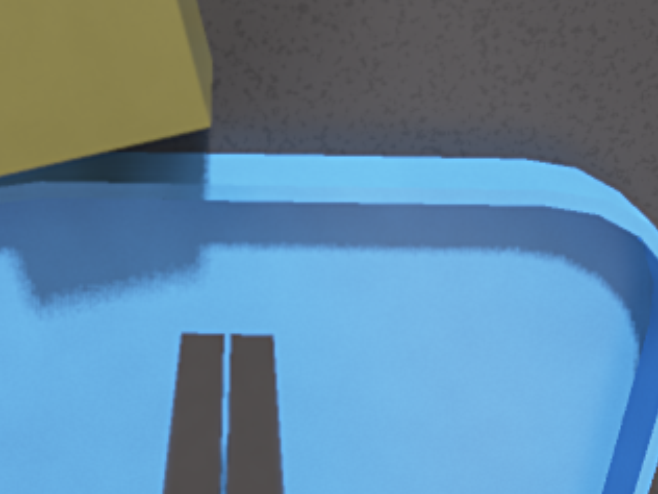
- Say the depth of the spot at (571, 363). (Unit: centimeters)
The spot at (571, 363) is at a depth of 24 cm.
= 24
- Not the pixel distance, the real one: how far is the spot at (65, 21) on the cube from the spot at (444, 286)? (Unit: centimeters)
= 12.1
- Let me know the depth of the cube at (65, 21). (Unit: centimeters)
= 14.3
